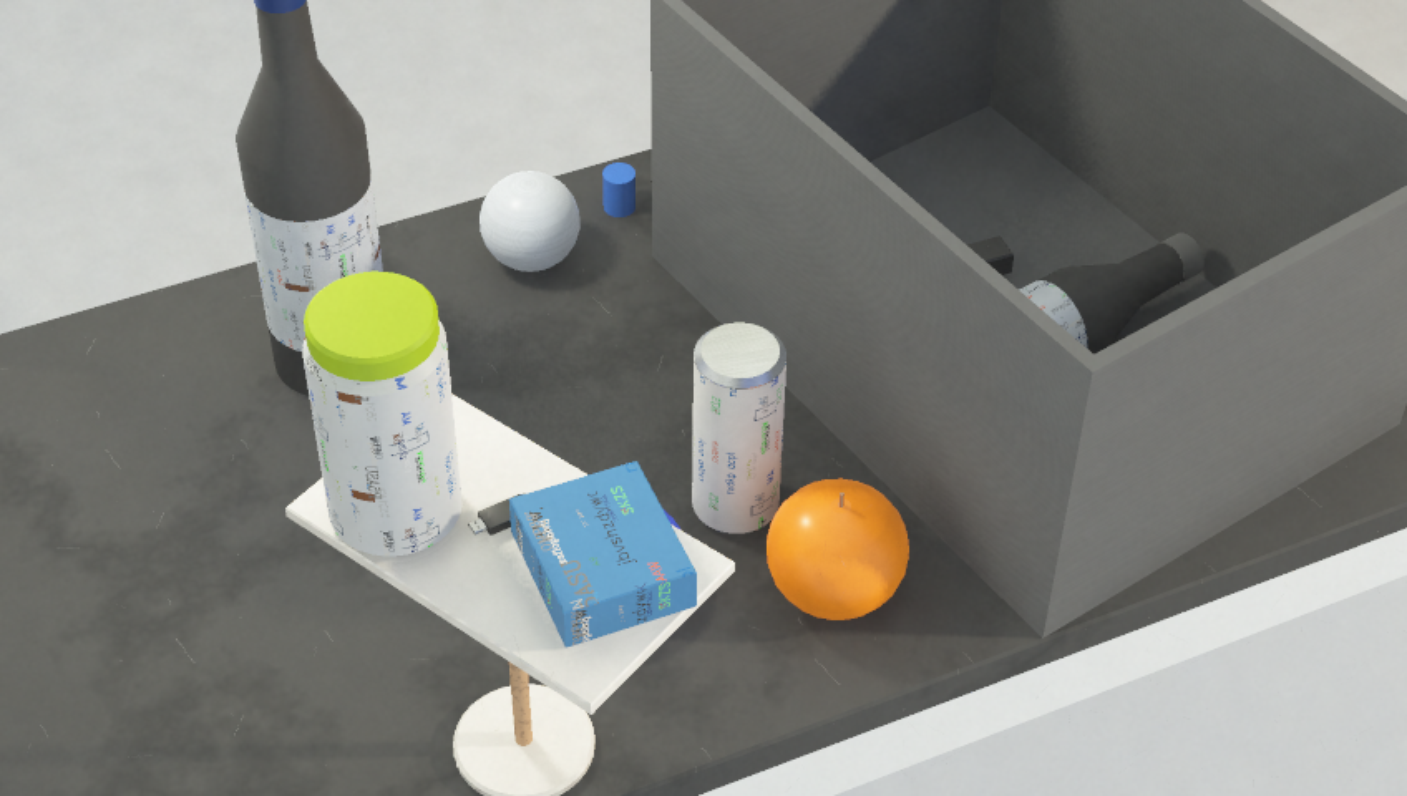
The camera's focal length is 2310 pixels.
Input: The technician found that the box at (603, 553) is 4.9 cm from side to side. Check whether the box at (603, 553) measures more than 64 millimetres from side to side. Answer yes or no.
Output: No.
